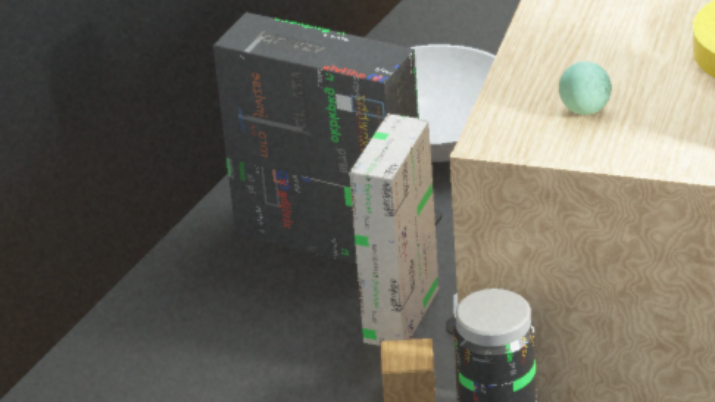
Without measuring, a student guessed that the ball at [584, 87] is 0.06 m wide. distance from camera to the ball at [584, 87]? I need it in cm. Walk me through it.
Real size ≈ 4.1 cm
Edges: (559, 87), (611, 87)
Size in the image = 611 - 559 = 52 px
Focal length ≈ 2580 px
Distance from the camera = focal length × real size / size in the image = 2580 × 4.1 / 52 = 203.4 cm
